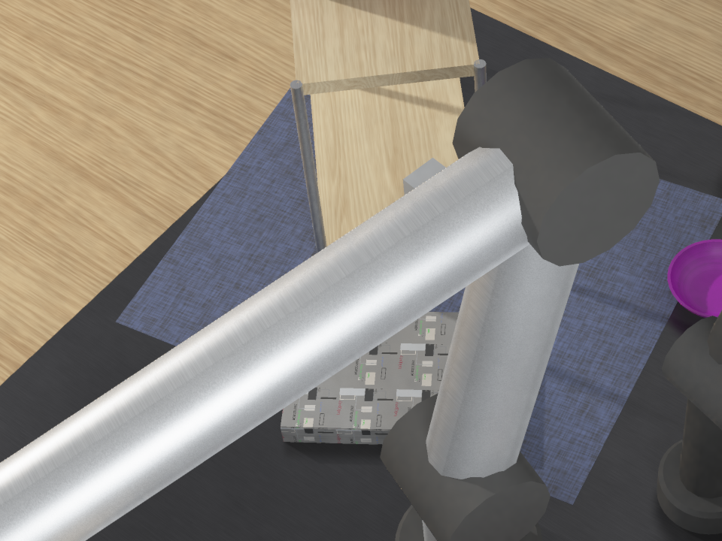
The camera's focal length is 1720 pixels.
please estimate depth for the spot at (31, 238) 10.1 feet
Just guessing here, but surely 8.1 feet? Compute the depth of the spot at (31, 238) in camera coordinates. 10.1 feet
